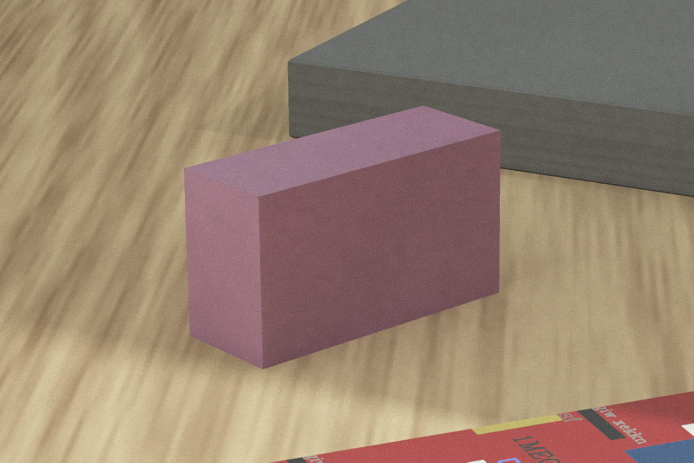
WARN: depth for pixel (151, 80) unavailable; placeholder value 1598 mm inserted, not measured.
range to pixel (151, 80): 947 mm
